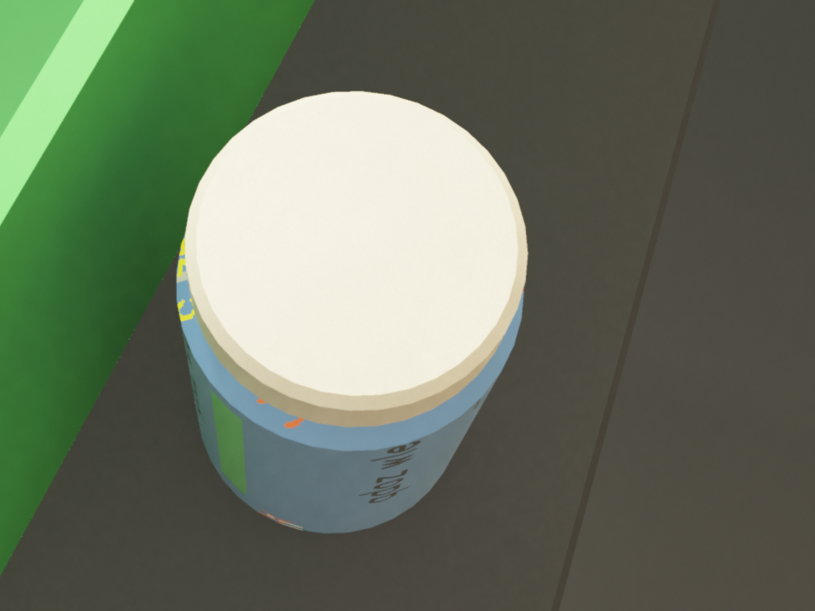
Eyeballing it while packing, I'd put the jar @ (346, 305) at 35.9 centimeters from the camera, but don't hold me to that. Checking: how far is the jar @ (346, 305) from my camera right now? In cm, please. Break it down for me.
Actual span ~ 6.2 cm
Endpoints: (176, 291), (517, 334)
Span in pixels = sqrt((517 - 176)**2 + (334 - 291)**2) = 344 px
Focal length ~ 1390 px
Depth = focal length * actual span / span in pixels = 1390 * 6.2 / 344 = 25.1 cm
